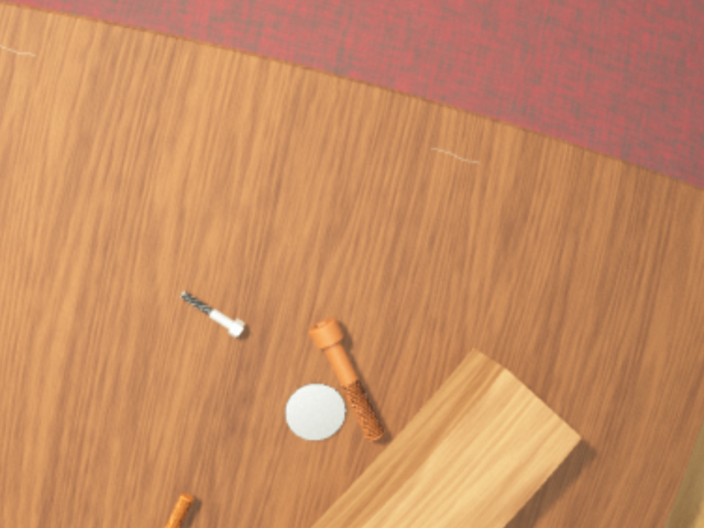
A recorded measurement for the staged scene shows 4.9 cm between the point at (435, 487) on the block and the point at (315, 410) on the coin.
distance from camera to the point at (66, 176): 20.7 cm
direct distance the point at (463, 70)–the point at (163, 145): 74.5 cm
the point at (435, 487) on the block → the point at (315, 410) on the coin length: 4.9 cm
